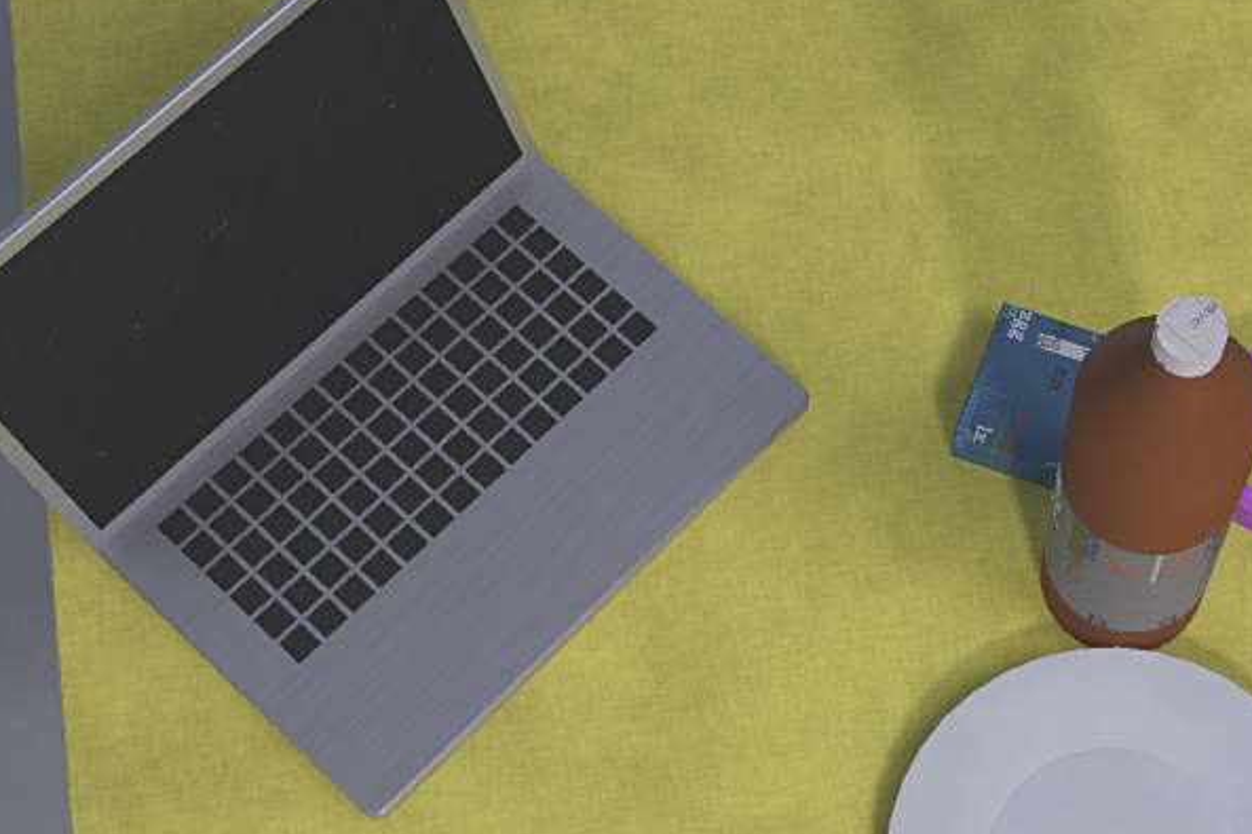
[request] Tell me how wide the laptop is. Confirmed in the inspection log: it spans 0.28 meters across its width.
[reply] 0.28 meters.
